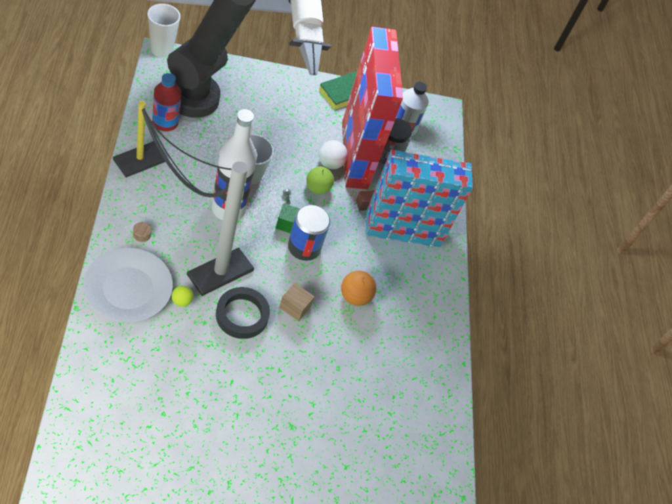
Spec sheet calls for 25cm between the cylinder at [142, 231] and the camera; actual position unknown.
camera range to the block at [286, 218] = 190cm
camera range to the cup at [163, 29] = 206cm
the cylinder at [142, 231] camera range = 183cm
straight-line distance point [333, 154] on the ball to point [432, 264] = 34cm
